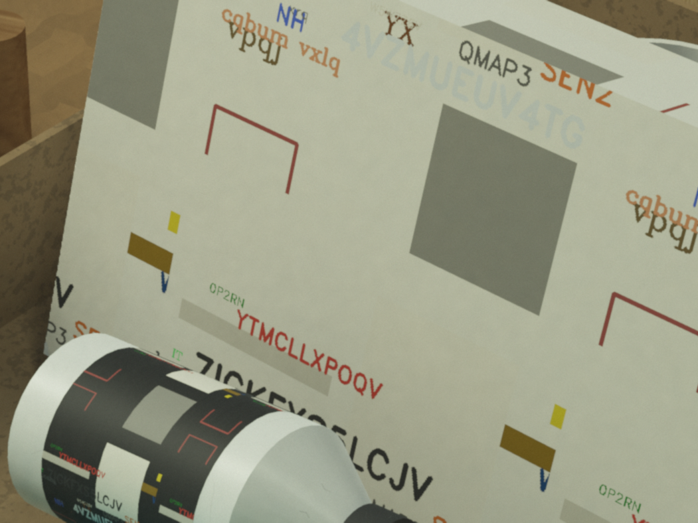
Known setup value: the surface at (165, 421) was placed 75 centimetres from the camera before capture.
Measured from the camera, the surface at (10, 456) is 77.7 centimetres away.
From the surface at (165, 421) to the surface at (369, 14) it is 13.6 centimetres.
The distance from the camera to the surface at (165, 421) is 75 centimetres.
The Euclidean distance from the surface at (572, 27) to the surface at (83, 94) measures 32.3 centimetres.
